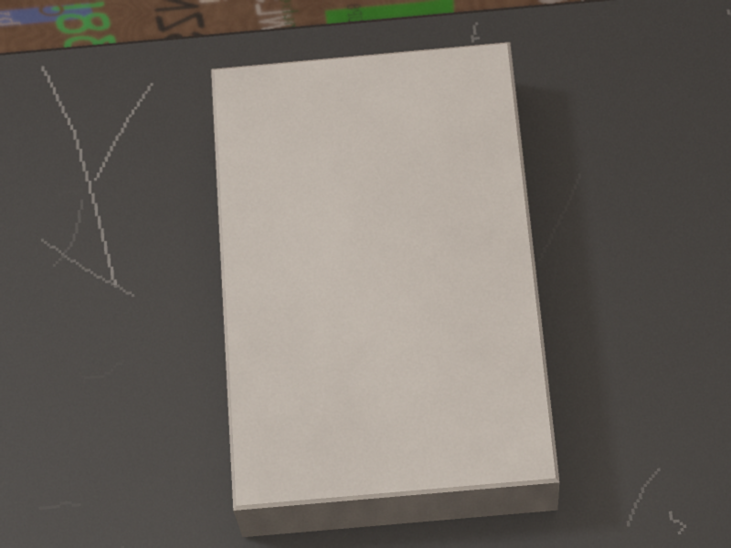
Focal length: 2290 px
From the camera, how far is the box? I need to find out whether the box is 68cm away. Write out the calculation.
Physical span: about 11.6 cm
Edges: (358, 56), (398, 524)
Span in pixels = sqrt((398 - 358)^2 + (524 - 56)^2) = 470 px
Distance = focal length * physical span / span in pixels = 2290 * 11.6 / 470 = 56.5 cm
